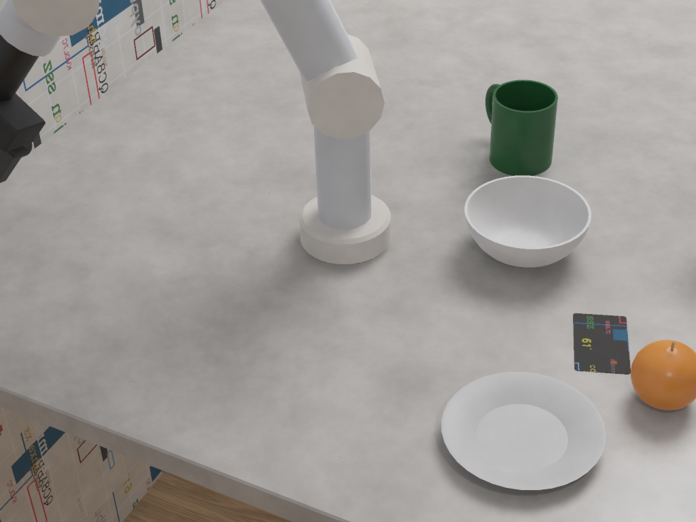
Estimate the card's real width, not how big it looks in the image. 54 mm
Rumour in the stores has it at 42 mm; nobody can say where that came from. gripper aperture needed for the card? 54 mm
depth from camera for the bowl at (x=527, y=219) 1352 mm
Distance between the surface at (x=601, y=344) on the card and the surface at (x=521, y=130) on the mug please 311 mm
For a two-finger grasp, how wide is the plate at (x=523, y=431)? 147 mm
